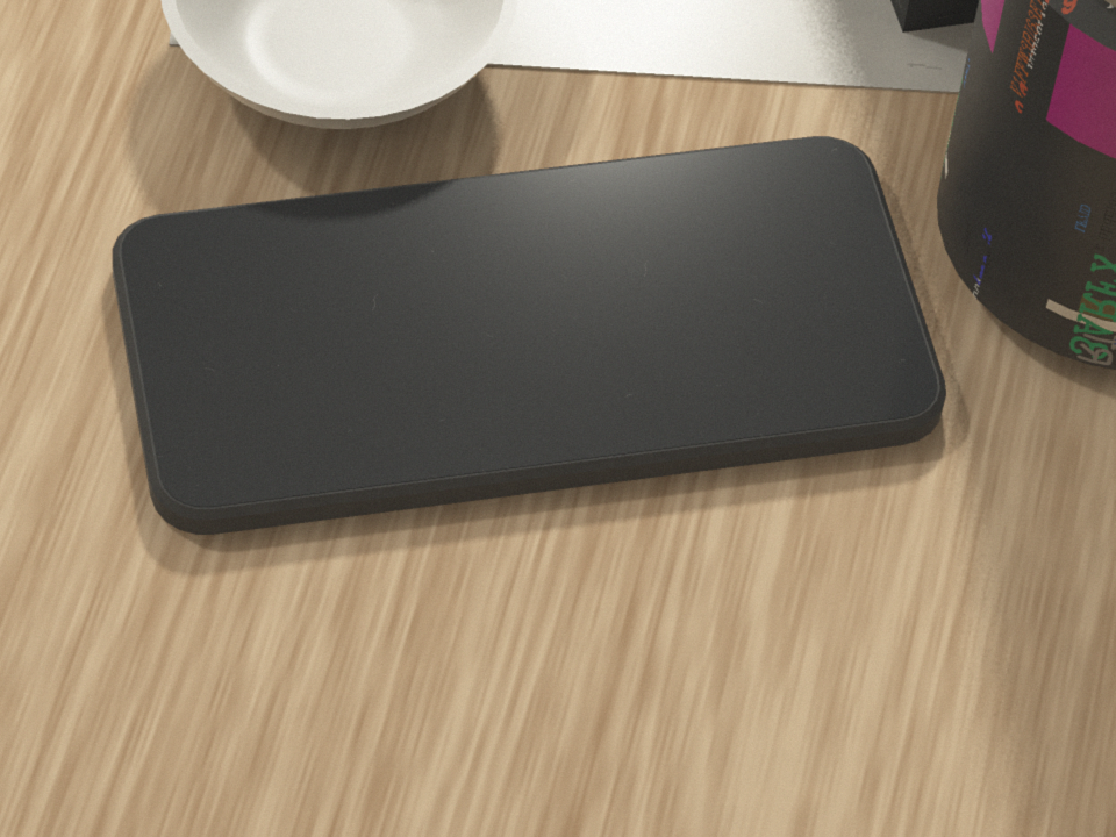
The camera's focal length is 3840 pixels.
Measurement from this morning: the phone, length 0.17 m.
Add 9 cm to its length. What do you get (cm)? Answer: 26 cm.
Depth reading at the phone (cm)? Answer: Approximately 82 cm.
